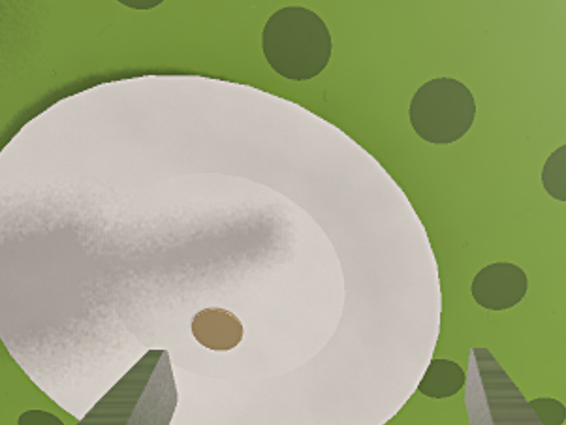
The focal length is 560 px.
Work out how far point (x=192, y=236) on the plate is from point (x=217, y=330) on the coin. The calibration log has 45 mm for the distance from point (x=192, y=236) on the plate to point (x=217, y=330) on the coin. 45 mm
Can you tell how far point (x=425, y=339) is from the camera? approx. 215 mm
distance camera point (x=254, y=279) approx. 238 mm
